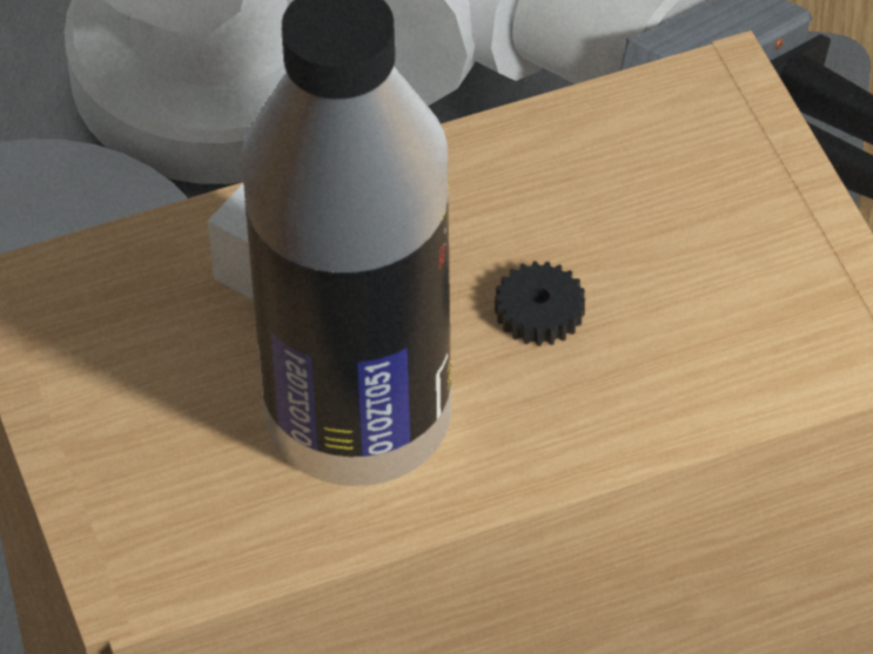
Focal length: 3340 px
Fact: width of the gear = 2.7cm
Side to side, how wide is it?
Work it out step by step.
Actual size ≈ 2.7 cm (as stated)
Answer: 2.7 cm
